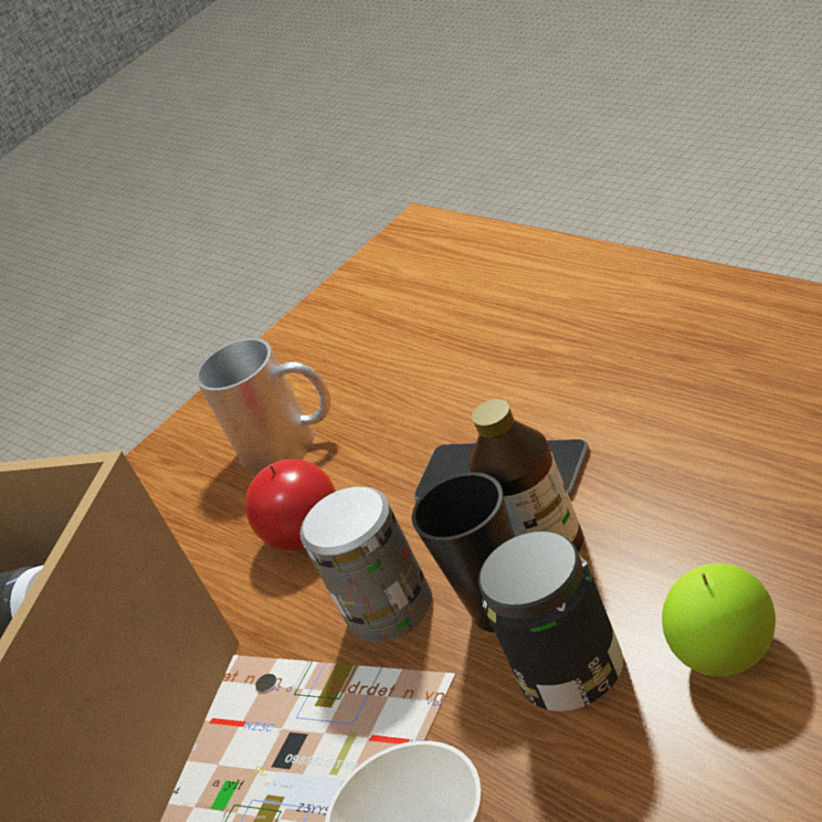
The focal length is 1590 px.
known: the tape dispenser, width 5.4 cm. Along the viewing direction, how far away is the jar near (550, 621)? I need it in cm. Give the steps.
Real span ≈ 7.8 cm
Edge pixels: (499, 641), (601, 600)
Span in pixels = sqrt((601 - 499)^2 + (641 - 600)^2) = 110 px
Depth = focal length * real span / span in pixels = 1590 * 7.8 / 110 = 112.7 cm
